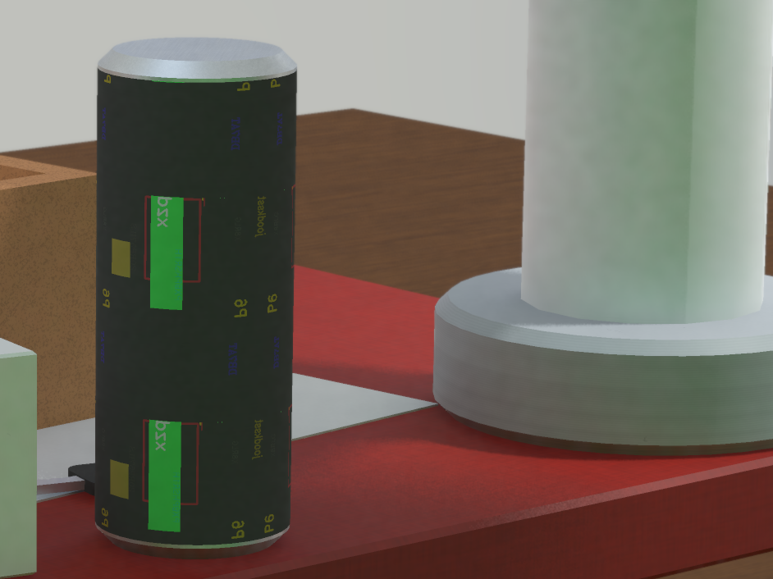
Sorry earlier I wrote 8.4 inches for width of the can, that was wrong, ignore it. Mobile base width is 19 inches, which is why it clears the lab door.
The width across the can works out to 2.1 inches.
